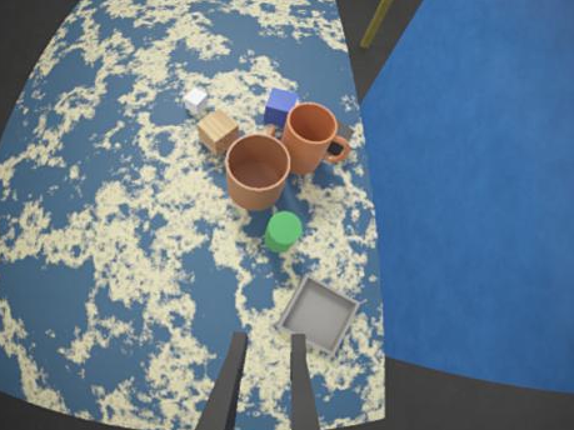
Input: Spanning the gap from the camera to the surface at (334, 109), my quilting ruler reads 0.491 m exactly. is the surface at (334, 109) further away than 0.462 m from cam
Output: yes
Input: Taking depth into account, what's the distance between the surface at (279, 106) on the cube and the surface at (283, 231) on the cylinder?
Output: approximately 0.2 m
